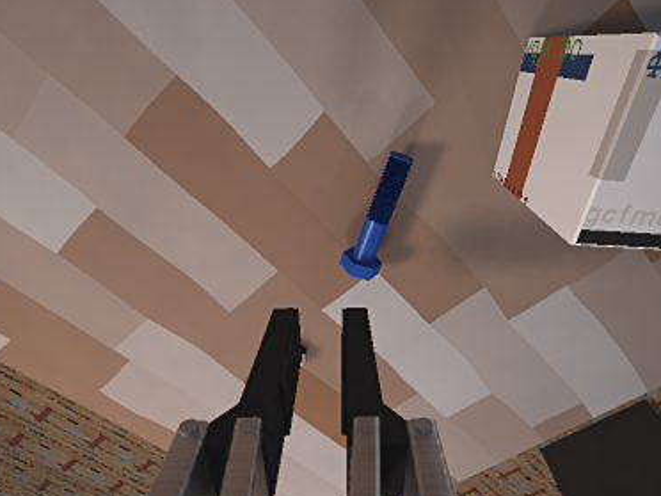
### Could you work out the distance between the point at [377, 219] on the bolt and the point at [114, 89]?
approximately 12.9 cm

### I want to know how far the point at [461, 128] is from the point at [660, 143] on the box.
approximately 8.3 cm

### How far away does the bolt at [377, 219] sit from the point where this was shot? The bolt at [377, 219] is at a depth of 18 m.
About 18.3 cm, going by the photo. Is 18 m a typo?

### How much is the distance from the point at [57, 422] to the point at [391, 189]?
approximately 162.3 cm

